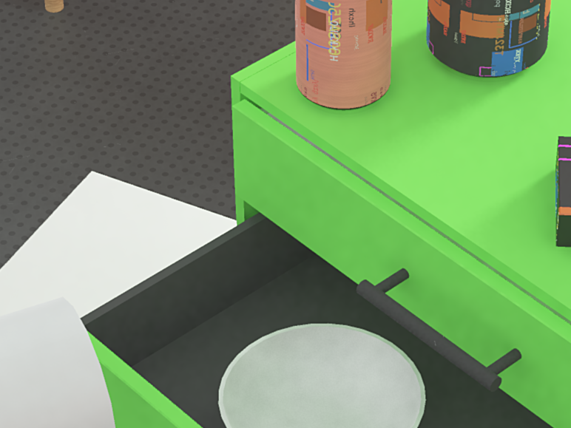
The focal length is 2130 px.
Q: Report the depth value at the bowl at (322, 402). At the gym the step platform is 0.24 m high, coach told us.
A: 1.51 m.
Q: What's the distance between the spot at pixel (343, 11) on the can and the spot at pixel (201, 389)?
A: 0.3 m.
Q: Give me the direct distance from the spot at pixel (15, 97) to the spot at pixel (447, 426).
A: 1.71 m.
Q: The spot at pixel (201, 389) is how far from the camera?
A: 1.53 m.
